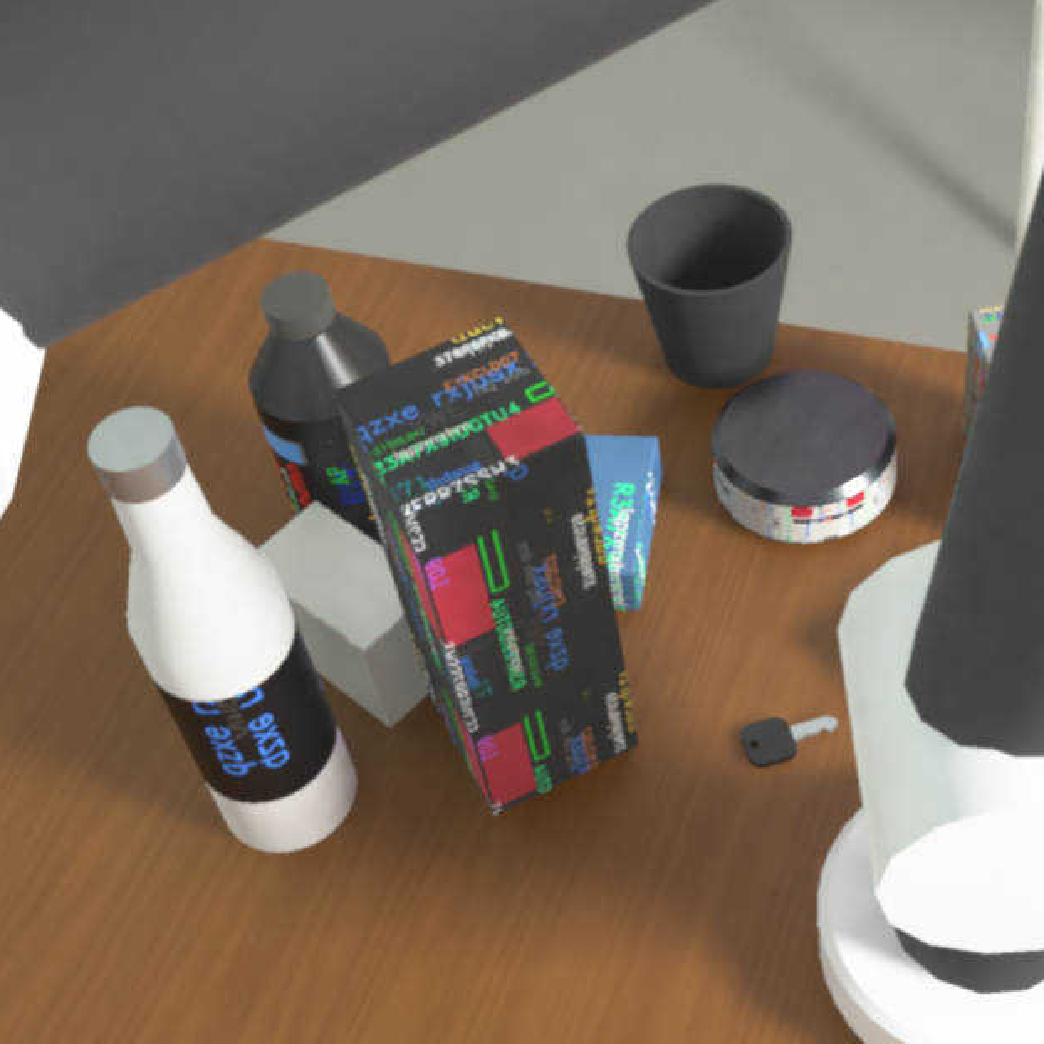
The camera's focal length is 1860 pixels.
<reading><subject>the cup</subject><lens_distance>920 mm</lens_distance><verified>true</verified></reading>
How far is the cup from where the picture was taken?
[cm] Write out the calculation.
Distance from the camera ≈ 92.0 cm (your figure)
No estimate is needed, so the answer is 92.0 cm.
